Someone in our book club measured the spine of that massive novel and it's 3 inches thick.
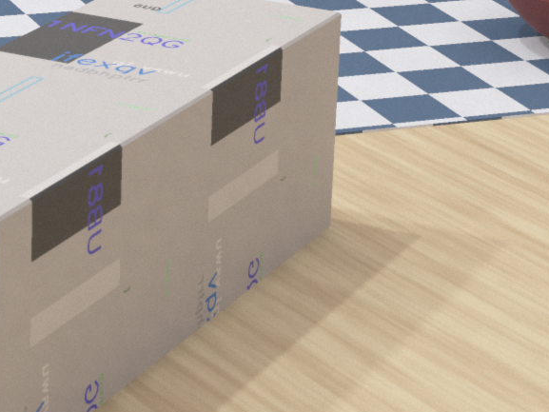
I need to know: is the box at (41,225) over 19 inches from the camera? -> yes
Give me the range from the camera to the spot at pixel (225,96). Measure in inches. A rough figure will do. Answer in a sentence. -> It's about 27 inches away.
